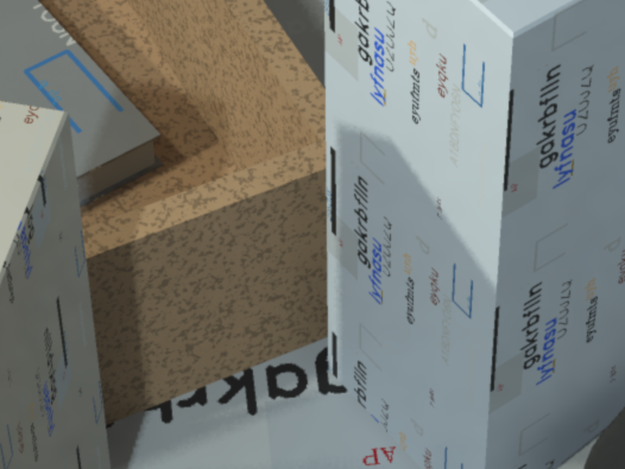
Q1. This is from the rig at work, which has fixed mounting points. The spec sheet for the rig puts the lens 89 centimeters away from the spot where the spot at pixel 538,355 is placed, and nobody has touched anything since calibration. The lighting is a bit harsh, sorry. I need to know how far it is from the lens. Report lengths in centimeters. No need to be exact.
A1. 89 centimeters

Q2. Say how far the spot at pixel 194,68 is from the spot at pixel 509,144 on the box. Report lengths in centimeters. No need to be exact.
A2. 29 centimeters

